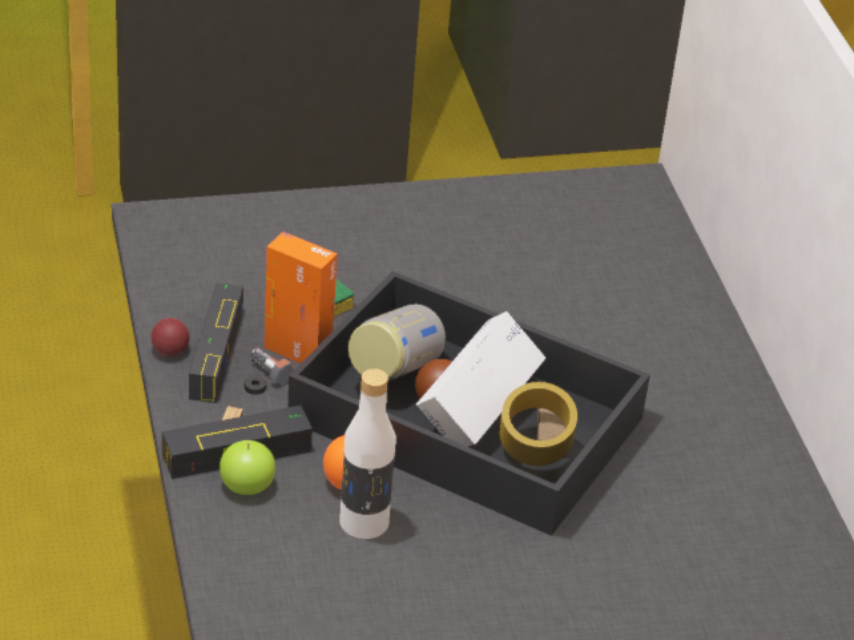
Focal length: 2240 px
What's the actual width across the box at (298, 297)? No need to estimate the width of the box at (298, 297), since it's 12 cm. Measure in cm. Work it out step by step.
Physical size = 12.0 cm (your figure)
There's nothing to calculate: the width is 12.0 cm.
